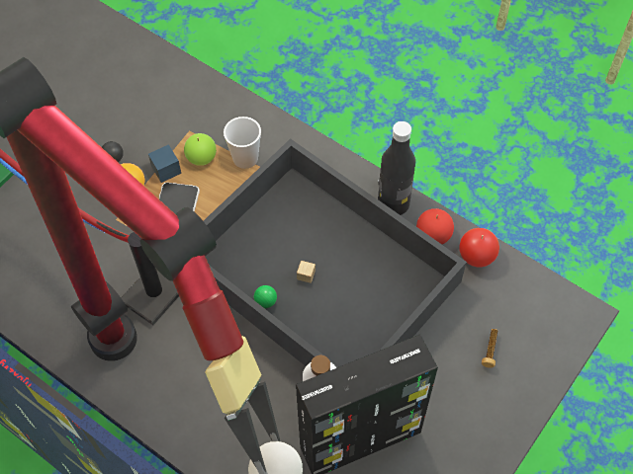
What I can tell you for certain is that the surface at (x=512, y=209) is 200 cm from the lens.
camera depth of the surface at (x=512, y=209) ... 200 cm
